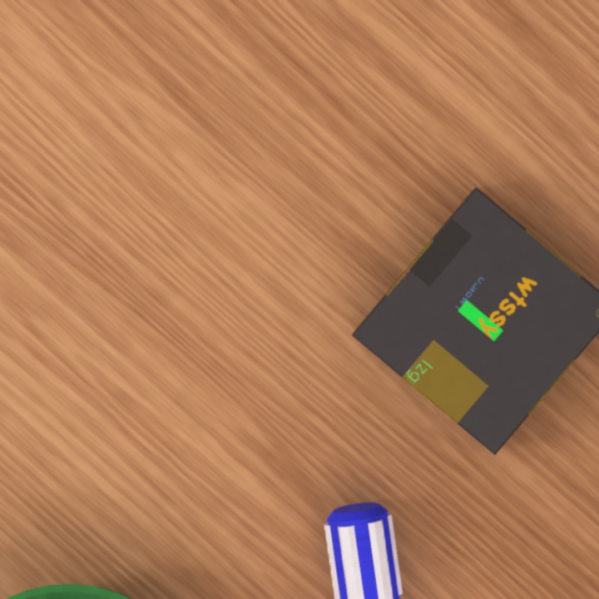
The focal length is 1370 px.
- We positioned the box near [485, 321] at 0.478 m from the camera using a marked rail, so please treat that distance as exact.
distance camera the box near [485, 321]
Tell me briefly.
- The depth is 0.478 m.
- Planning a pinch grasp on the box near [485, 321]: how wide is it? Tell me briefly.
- 0.065 m wide.
